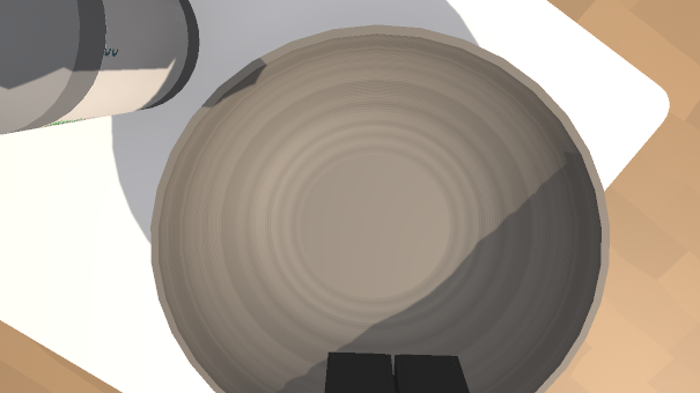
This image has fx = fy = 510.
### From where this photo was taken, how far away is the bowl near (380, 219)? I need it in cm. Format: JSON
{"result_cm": 23.7}

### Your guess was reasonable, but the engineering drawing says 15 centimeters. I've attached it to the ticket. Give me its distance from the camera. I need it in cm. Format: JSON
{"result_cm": 15}

